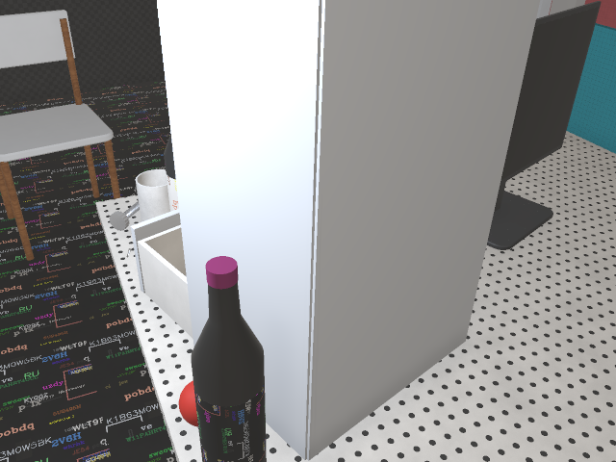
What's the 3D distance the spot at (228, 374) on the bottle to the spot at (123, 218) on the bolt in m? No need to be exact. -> 0.65
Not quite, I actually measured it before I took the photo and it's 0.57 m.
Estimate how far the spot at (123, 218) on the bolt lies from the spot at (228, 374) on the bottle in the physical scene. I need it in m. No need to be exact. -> 0.57
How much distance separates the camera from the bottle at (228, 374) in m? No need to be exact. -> 0.51
